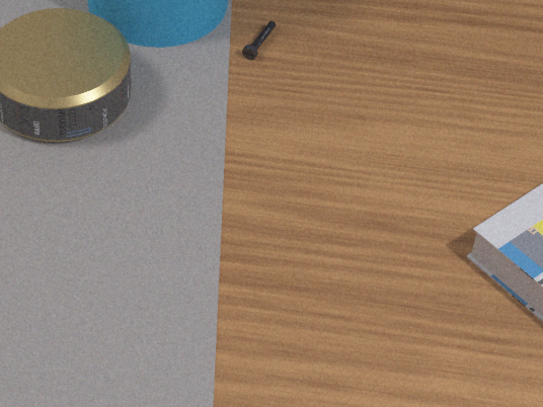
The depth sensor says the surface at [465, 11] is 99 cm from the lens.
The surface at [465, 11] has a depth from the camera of 99 cm.
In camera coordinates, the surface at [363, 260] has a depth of 84 cm.
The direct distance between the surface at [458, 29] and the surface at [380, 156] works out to 13 cm.
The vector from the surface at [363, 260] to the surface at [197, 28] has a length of 20.5 cm.
